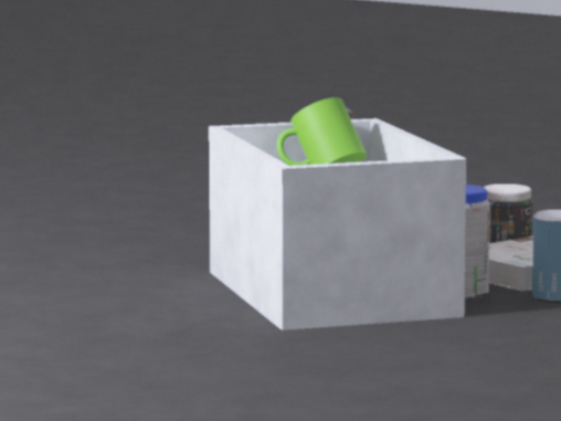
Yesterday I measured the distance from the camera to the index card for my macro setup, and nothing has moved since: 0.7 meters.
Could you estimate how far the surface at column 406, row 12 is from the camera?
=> About 7.15 meters.
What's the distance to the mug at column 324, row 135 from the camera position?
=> About 3.43 meters.
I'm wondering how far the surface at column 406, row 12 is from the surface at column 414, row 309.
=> About 4.01 meters.
